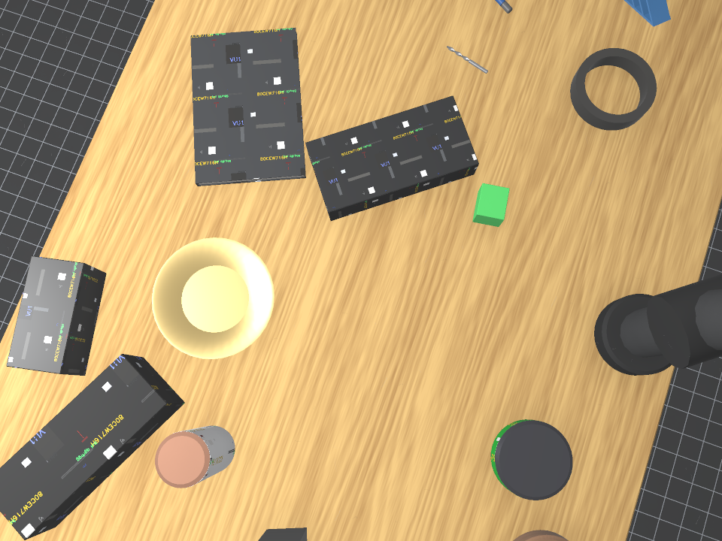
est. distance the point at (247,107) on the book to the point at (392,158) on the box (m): 0.196
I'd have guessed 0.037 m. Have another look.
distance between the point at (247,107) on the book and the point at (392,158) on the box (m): 0.196
